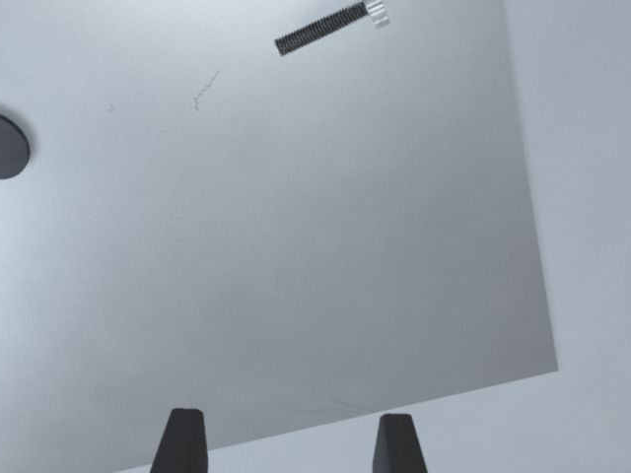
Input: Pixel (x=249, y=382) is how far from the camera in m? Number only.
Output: 0.256
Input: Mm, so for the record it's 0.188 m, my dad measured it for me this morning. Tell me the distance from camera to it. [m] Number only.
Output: 0.188
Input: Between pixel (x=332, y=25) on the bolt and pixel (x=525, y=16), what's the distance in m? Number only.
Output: 0.038
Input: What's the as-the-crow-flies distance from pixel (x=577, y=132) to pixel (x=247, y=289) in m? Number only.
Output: 0.086
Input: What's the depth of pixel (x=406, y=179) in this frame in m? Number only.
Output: 0.149
